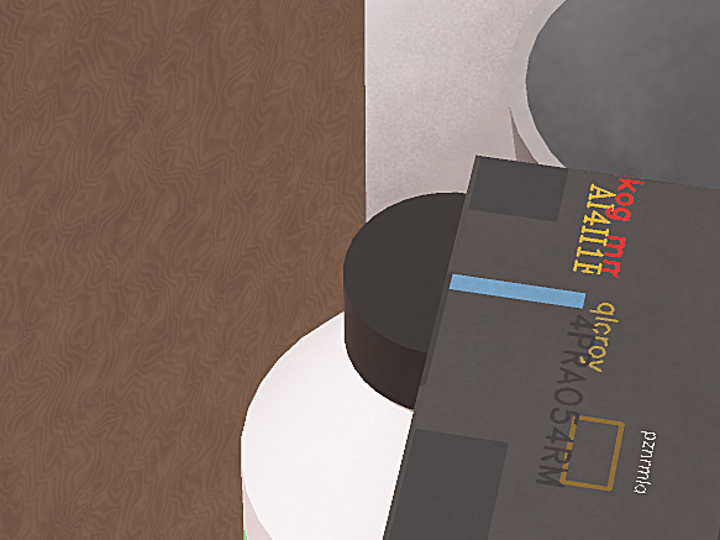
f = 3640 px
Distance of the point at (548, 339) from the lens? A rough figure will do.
42 cm.
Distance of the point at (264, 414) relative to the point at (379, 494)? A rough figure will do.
3 cm.
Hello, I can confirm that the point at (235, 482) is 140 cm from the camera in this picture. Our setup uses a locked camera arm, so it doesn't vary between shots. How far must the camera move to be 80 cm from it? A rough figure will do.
60 cm.
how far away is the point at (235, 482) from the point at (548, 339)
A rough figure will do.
97 cm.
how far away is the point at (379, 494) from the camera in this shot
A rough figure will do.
53 cm.
